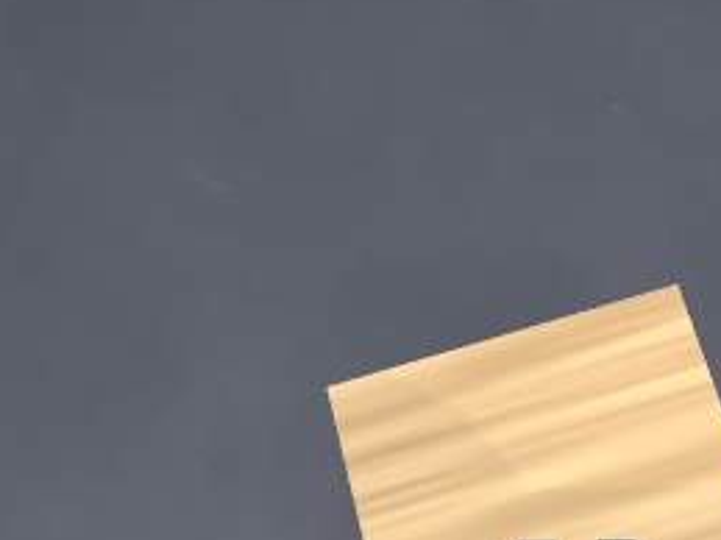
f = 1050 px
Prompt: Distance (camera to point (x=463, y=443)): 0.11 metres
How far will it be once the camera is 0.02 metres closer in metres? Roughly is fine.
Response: That comes to 0.09 metres.

